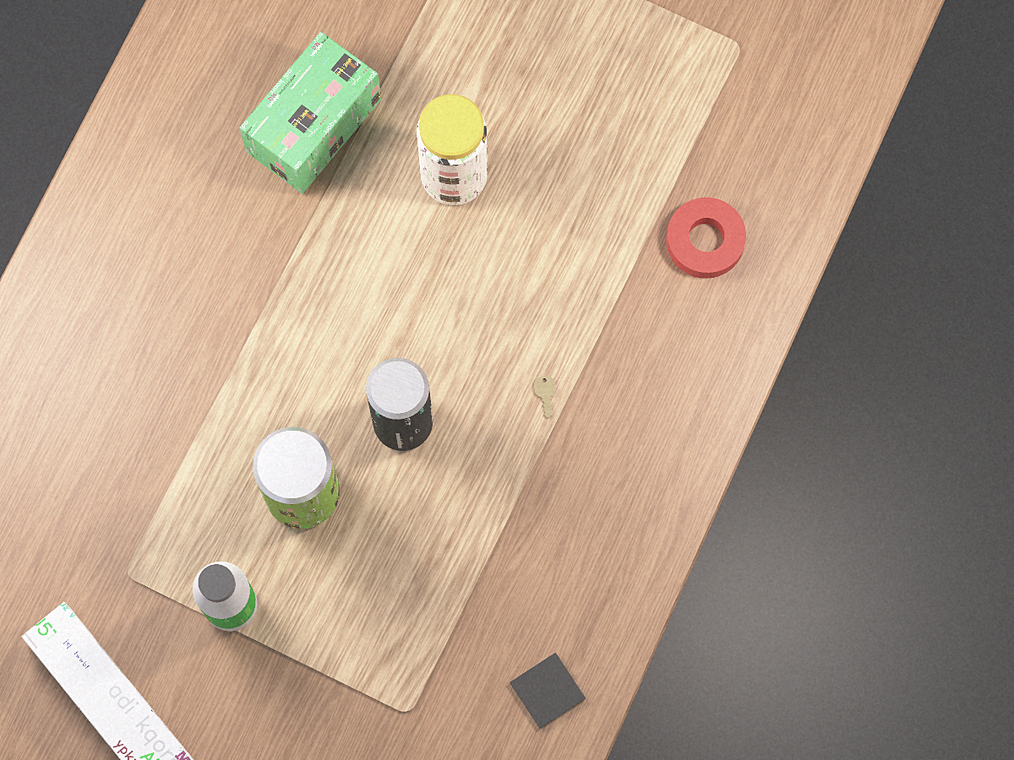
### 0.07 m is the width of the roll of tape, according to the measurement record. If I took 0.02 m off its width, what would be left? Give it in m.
0.05

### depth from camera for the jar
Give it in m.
2.26

